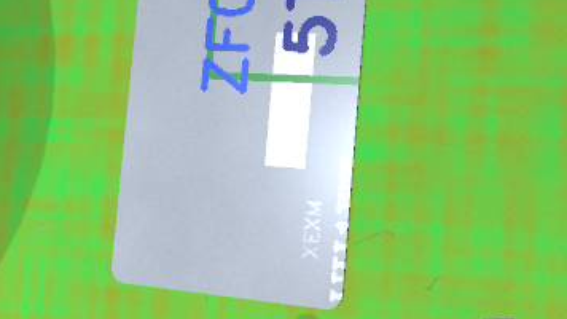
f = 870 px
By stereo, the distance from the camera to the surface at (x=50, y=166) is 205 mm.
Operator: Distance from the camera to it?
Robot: 205 mm
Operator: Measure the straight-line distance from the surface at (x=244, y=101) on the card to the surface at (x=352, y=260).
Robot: Roughly 41 mm
